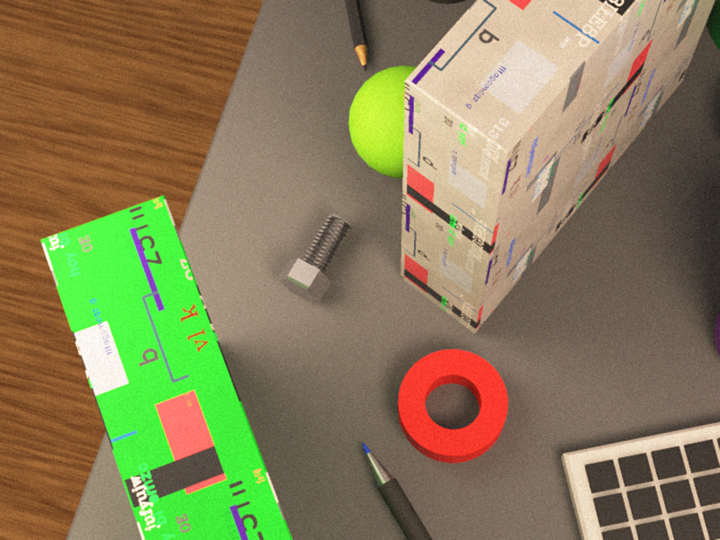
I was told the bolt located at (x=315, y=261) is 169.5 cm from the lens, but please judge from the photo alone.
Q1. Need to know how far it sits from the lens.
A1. The bolt located at (x=315, y=261) sits 87.1 cm from the camera.

